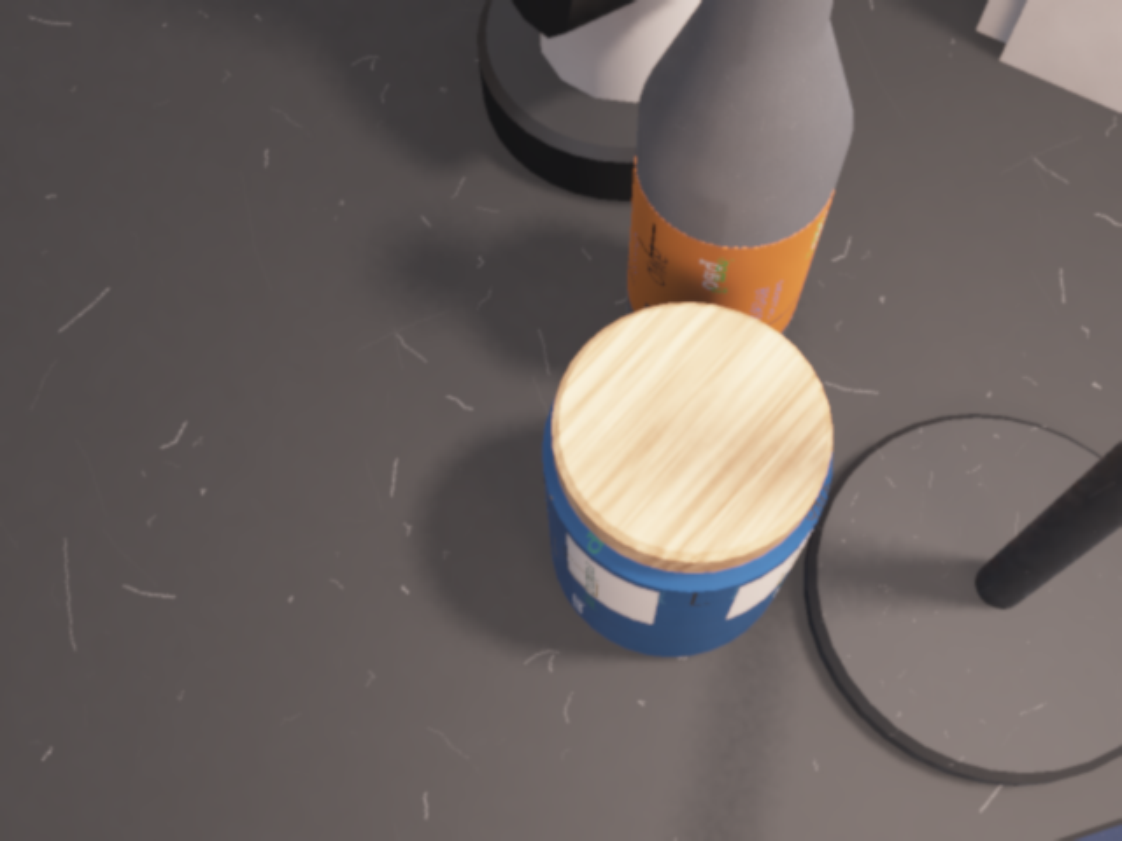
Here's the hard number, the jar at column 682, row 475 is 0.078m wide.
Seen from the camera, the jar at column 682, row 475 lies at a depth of 0.323m.
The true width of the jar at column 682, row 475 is 0.078m.
